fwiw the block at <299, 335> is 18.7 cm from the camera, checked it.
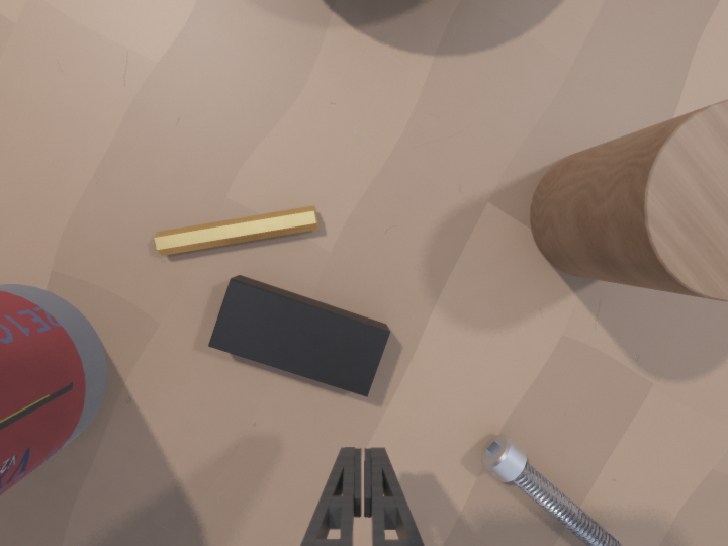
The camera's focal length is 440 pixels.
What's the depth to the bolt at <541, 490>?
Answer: 20.2 cm
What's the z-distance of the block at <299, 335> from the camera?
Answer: 18.7 cm
